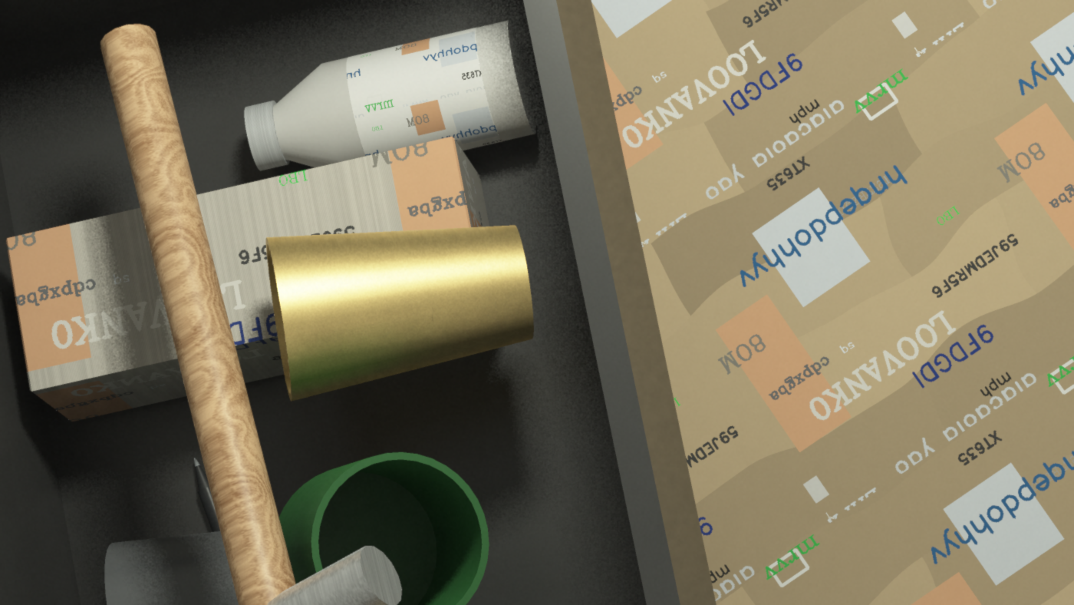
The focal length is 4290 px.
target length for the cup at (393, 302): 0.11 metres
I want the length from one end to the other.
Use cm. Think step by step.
Distance ≈ 183.0 cm
Edges: (275, 319), (529, 280)
Size in pixels = √((529 - 275)² + (319 - 280)²) = 257 px
Physical size = distance × size in pixels / focal length = 183.0 × 257 / 4290 = 11.0 cm
